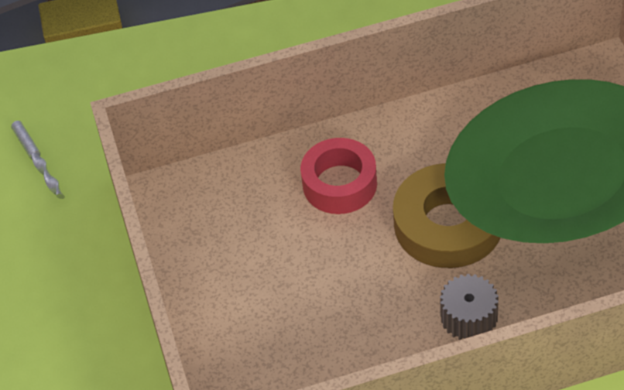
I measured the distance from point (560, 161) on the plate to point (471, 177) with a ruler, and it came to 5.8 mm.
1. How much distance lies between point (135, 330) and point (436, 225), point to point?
20.2 cm
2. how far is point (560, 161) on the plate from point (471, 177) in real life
5.8 mm can't be right. It looks like about 5.8 cm.
